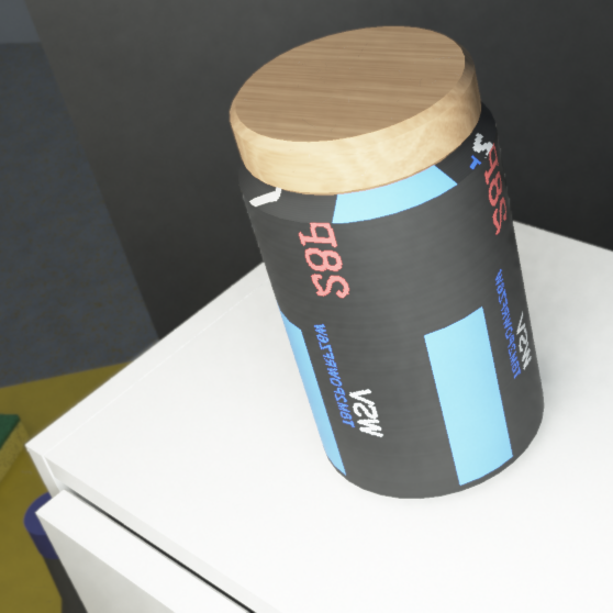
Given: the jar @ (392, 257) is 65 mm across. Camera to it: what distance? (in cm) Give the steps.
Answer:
Actual span = 6.5 cm, as given
Edge pixels: (277, 301), (513, 225)
Span in the image = sqrt((513 - 277)^2 + (301 - 225)^2) = 248 px
Focal length ≈ 1210 px
Distance from the camera = focal length * actual span / span in the image = 1210 * 6.5 / 248 = 31.7 cm
